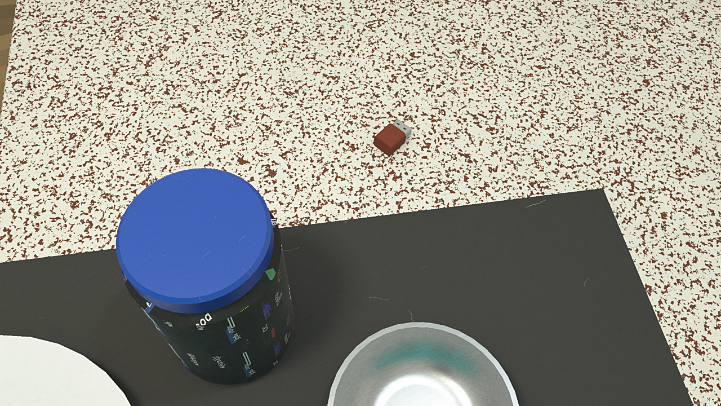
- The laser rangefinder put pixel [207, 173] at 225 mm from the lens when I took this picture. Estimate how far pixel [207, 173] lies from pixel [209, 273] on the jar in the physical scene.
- 40 mm
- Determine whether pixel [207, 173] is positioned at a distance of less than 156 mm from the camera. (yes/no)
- No
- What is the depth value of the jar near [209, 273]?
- 205 mm
